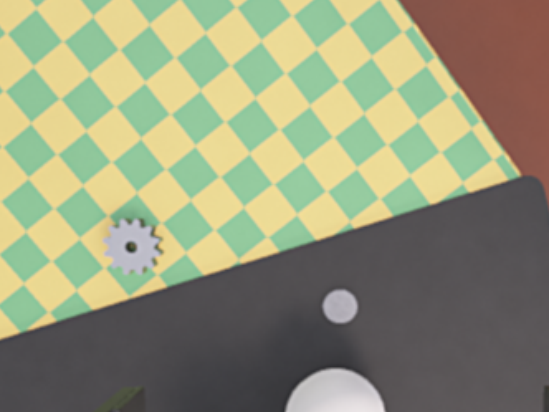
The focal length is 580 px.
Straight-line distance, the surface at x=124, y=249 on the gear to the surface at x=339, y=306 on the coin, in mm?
152 mm
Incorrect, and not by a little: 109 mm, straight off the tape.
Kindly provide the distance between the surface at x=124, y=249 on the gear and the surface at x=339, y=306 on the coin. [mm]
109 mm
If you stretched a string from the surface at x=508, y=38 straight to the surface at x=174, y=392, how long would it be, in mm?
655 mm
